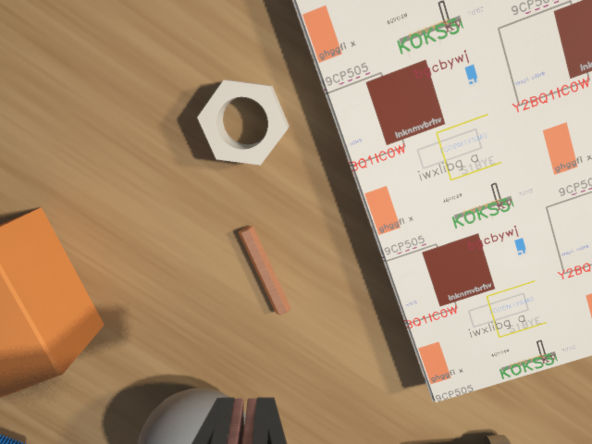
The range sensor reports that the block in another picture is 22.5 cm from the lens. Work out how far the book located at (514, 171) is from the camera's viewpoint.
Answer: 18.1 cm.
